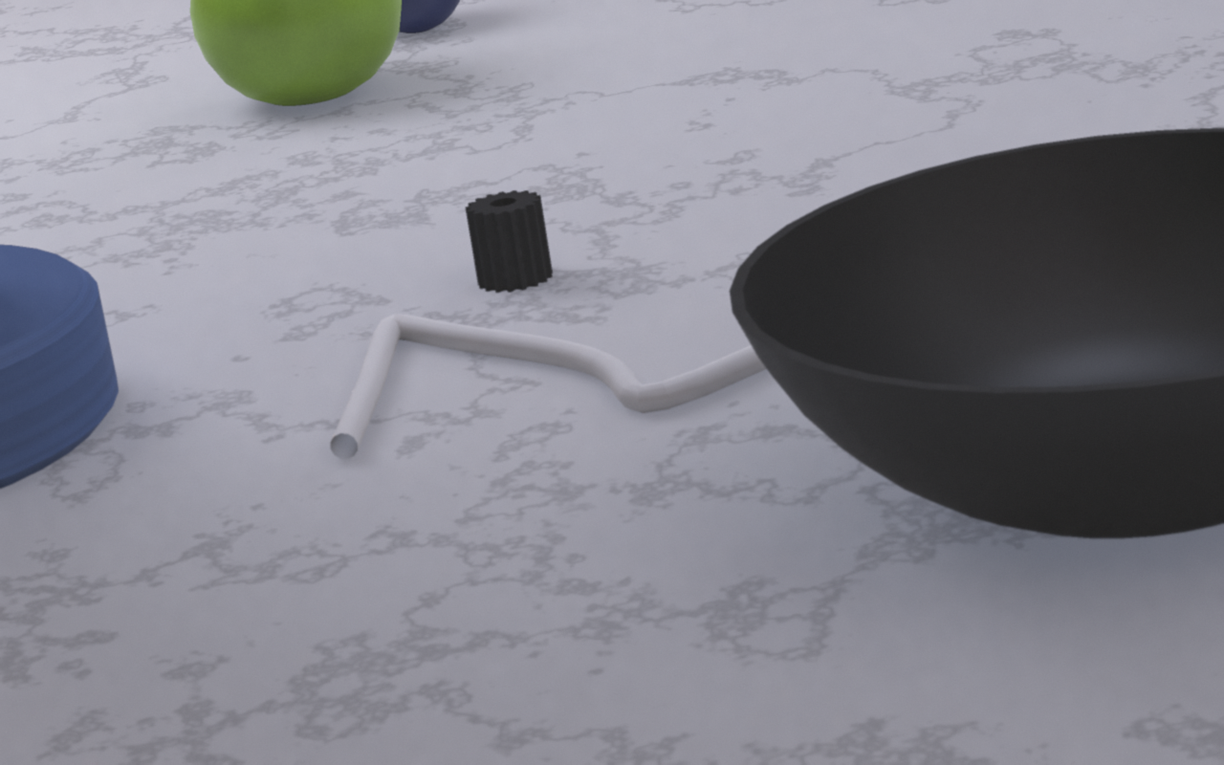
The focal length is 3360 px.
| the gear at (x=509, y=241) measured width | 2.1 cm |
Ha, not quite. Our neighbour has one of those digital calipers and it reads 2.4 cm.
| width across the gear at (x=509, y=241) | 2.4 cm |
